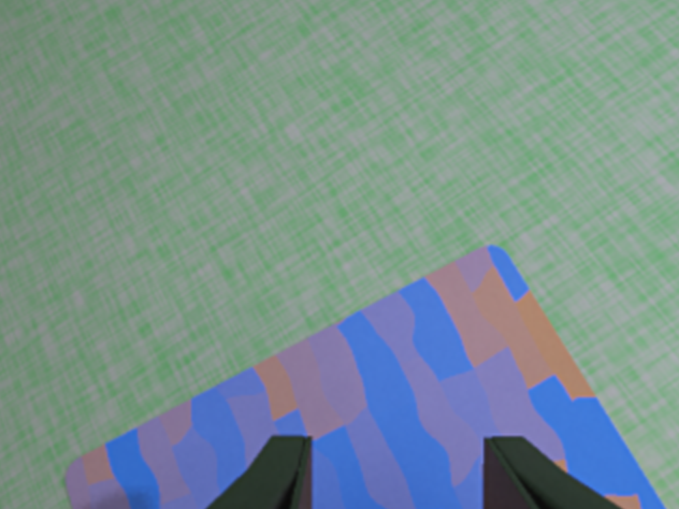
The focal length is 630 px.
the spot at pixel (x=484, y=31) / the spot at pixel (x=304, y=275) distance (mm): 145
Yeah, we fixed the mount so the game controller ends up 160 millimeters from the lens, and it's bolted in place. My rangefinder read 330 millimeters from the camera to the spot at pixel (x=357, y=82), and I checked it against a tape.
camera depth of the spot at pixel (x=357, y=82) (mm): 330
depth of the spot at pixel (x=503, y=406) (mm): 267
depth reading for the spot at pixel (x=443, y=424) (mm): 269
